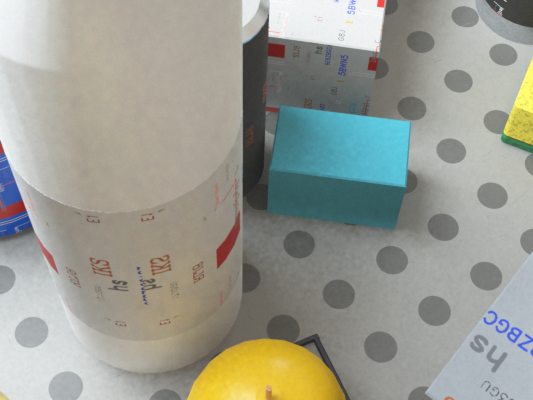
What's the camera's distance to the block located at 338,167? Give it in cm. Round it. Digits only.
48
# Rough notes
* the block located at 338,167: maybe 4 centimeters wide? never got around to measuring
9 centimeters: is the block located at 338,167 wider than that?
no
